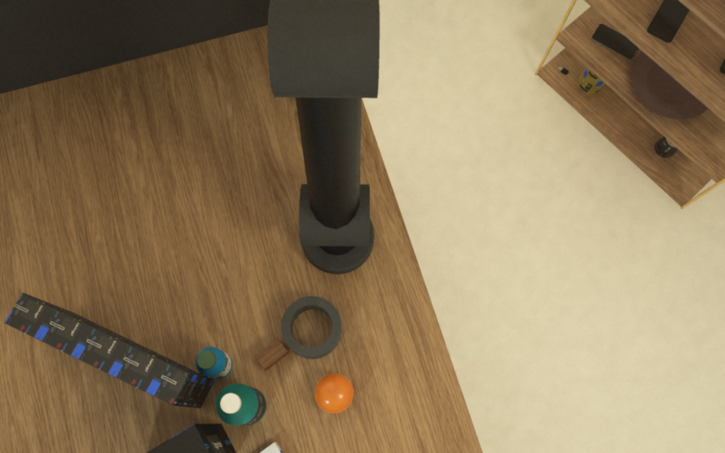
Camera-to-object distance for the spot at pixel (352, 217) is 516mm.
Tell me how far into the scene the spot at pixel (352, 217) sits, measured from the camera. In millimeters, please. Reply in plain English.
Based on your figure, 516mm.
